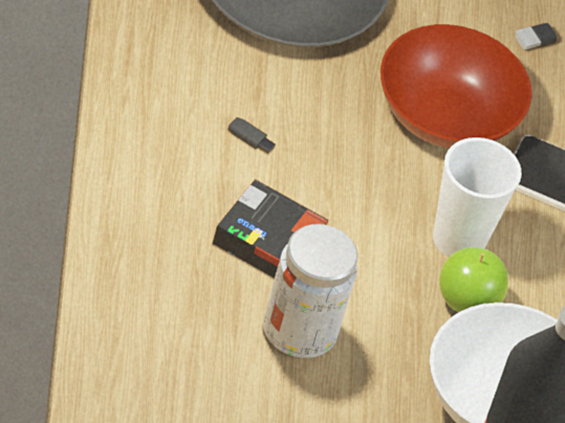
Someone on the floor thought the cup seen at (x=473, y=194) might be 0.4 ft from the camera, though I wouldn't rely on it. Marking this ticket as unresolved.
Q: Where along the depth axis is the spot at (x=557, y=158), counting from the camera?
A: 14.7 ft.
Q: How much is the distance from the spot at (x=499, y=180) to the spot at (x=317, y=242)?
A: 0.8 ft.
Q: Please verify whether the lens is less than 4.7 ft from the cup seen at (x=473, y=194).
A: No.
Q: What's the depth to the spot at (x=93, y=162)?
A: 14.3 ft.
